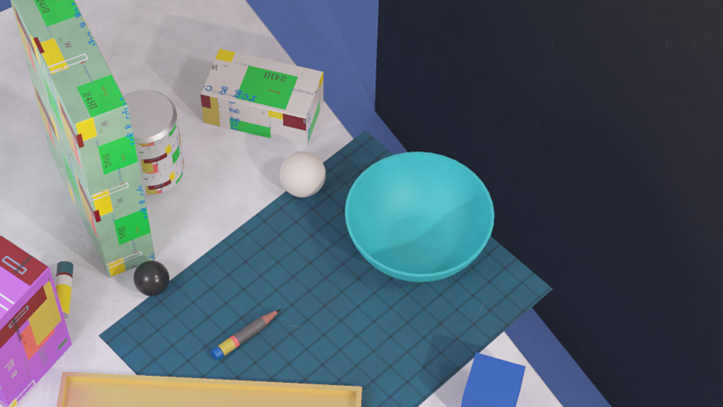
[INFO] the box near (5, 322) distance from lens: 1.53 m.
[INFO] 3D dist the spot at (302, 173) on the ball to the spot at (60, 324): 0.32 m.
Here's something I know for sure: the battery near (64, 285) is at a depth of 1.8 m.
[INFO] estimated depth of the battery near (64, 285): 1.8 m.
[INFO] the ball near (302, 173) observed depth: 1.85 m.
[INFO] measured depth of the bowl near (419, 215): 1.88 m.
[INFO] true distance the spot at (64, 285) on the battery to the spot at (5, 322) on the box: 0.19 m.
